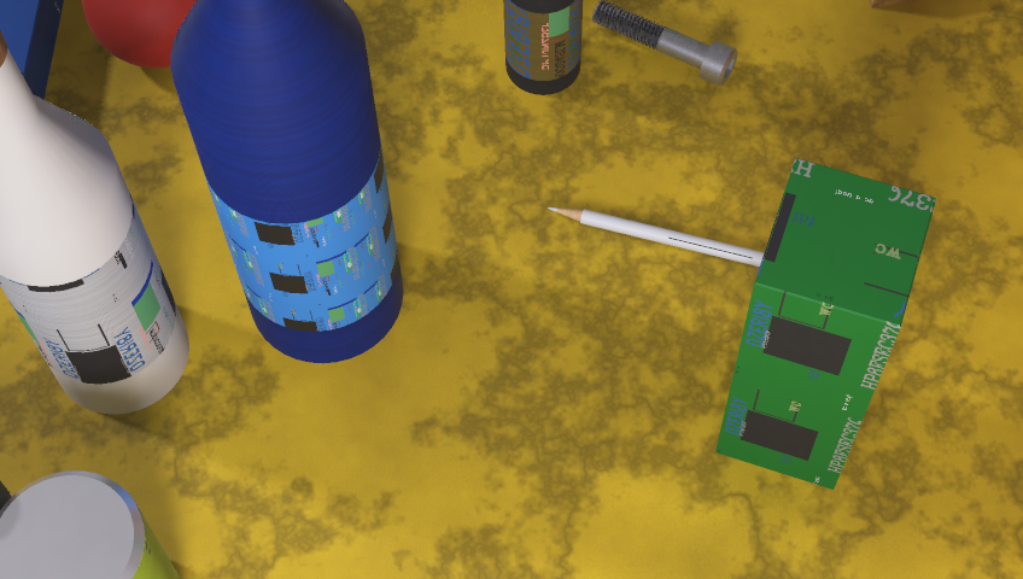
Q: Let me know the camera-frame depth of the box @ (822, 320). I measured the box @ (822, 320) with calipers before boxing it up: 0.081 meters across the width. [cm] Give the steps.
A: Actual span ≈ 8.1 cm (given)
Edges: (749, 305), (892, 345)
Apparent span = √((892 - 749)² + (345 - 305)²) = 148 px
Focal length ≈ 1690 px
Depth = focal length · actual span / apparent span = 1690 · 8.1 / 148 = 92.5 cm
